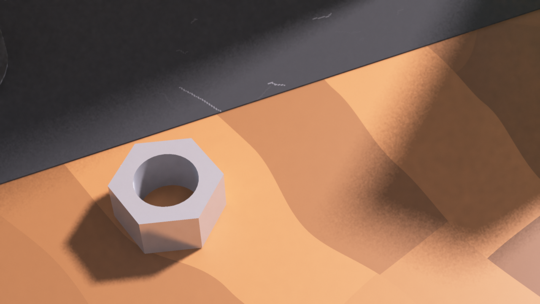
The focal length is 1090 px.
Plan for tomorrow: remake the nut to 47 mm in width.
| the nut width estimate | 36 mm |
